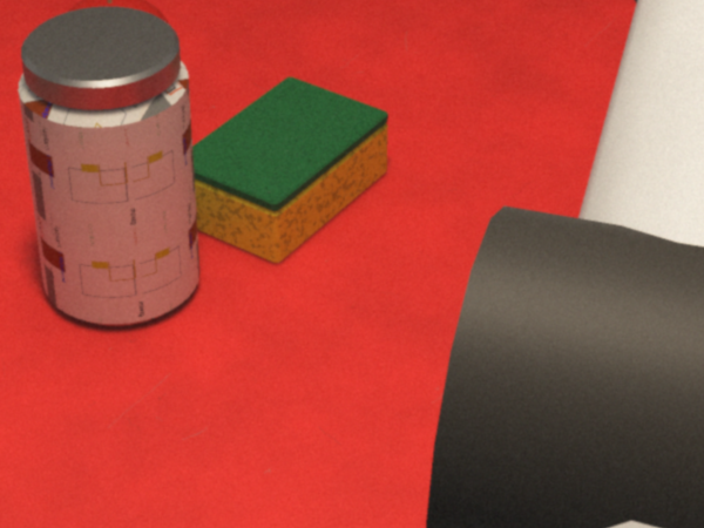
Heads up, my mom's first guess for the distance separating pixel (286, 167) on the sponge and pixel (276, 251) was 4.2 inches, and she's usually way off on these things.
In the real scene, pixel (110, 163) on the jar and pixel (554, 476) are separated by 16.7 inches, point to point.
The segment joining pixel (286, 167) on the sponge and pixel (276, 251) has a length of 1.7 inches.
